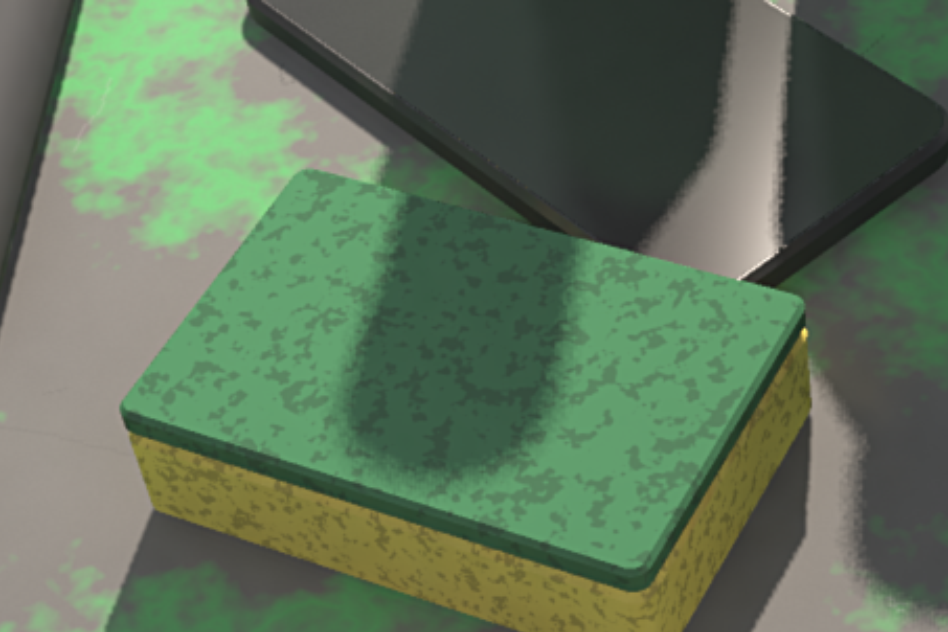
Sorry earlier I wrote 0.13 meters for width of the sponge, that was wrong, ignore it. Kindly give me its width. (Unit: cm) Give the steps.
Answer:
Distance from the camera ~ 50.5 cm
Edges: (404, 590), (526, 224)
Span in the image = sqrt((526 - 404)**2 + (590 - 224)**2) = 386 px
Focal length ~ 2820 px
Real span = distance from the camera * span in the image / focal length = 50.5 * 386 / 2820 = 6.9 cm
